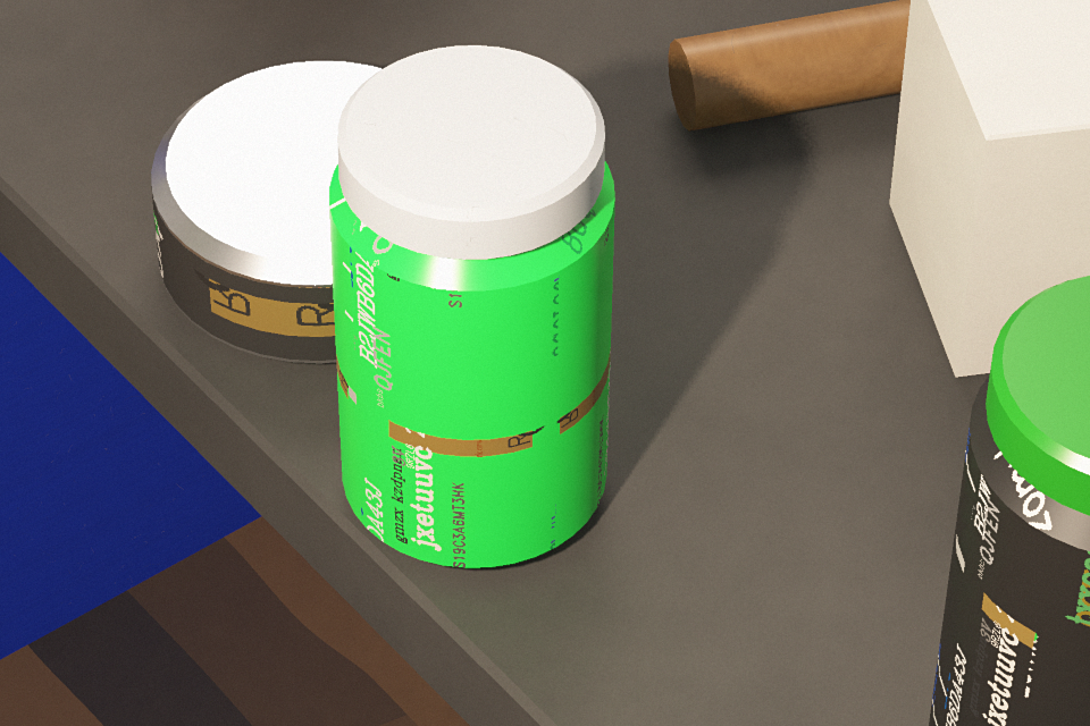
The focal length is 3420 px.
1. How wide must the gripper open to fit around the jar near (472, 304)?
63 millimetres
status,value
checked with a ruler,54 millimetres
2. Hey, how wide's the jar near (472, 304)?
54 millimetres
